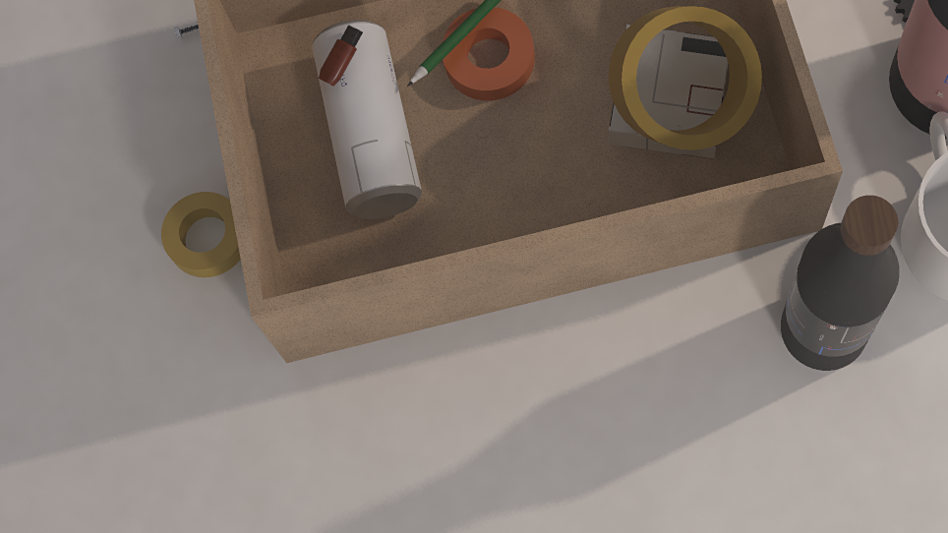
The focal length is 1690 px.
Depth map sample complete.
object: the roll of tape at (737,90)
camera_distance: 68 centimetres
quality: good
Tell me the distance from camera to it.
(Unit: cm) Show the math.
Distance from the camera ≈ 68.0 cm (your figure)
There's nothing to calculate: the depth is 68.0 cm.
